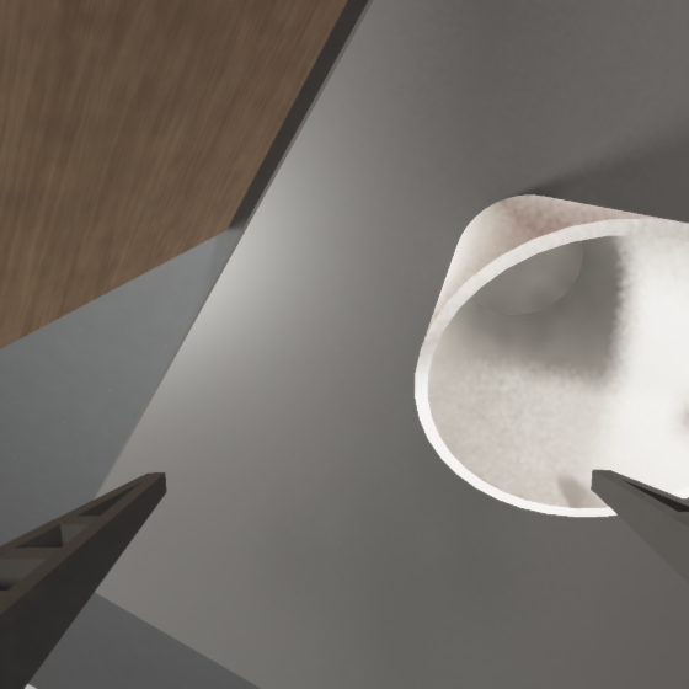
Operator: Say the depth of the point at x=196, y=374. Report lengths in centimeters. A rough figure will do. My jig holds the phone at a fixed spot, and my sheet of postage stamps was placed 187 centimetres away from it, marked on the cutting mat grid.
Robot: Approximately 25 centimetres.
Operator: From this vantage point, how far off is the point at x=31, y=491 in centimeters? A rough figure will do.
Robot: Approximately 181 centimetres.
